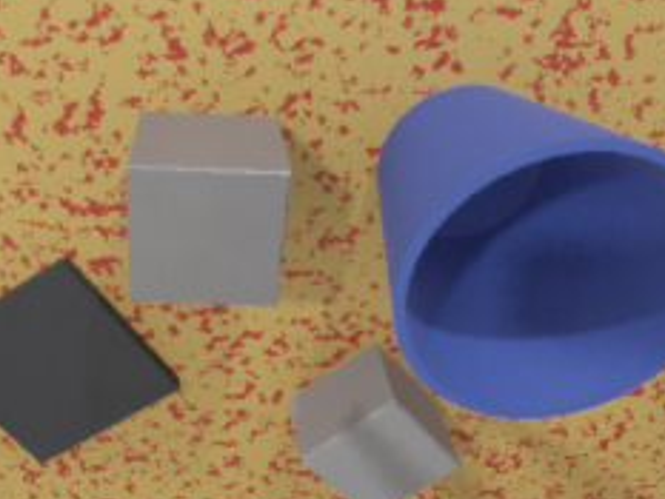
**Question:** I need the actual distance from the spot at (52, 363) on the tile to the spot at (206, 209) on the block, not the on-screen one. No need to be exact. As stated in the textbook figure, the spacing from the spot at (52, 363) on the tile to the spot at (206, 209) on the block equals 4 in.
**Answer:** 4 in

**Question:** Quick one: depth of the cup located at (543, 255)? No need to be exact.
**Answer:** approximately 9 in

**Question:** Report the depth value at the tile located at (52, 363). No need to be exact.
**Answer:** approximately 9 in

